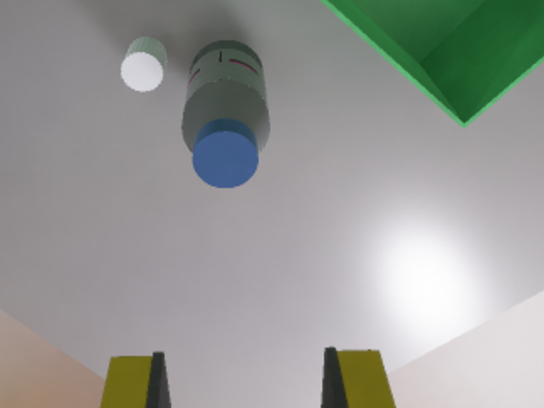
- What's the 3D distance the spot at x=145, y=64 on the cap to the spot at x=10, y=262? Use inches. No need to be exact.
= 8
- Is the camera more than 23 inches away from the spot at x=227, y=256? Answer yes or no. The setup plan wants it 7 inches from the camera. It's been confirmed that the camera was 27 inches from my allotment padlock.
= No
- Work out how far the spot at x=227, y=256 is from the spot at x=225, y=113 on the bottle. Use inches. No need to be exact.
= 7
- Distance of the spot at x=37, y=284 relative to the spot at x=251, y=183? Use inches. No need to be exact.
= 7
